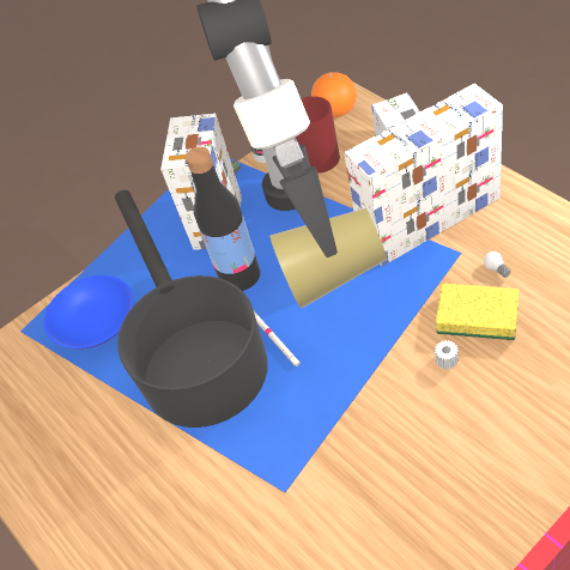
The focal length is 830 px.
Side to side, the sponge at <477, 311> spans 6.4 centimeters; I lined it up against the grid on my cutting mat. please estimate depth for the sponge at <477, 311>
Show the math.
Real size: about 6.4 cm (as stated)
Endpoints: (475, 335), (479, 286)
Apparent size = sqrt((479 - 475)^2 + (335 - 286)^2) = 49 px
Distance = focal length * real size / apparent size = 830 * 6.4 / 49 = 108.4 cm
